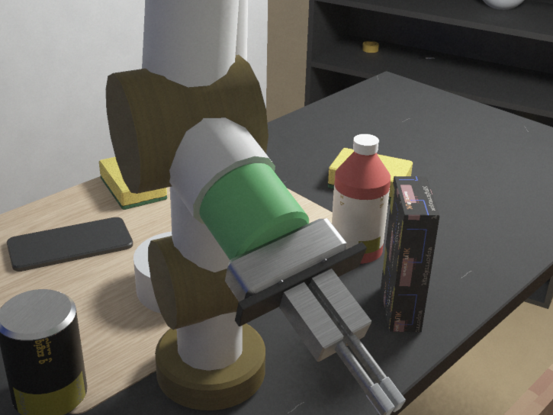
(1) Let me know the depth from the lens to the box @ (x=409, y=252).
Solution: about 83.4 cm
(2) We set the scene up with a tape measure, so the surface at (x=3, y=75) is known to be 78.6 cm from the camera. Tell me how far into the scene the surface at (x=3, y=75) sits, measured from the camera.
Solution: 78.6 cm
